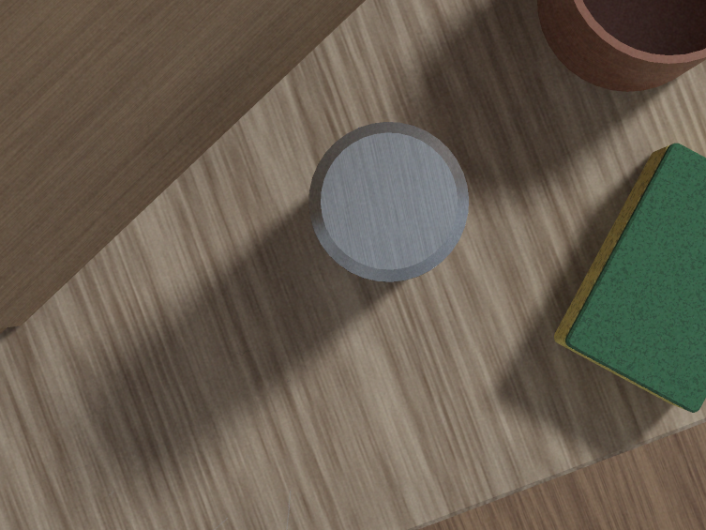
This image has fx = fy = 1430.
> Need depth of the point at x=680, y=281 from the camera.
About 22.2 in
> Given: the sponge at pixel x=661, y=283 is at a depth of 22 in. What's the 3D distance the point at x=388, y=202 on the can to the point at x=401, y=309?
About 5.4 in
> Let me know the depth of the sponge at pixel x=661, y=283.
22 in
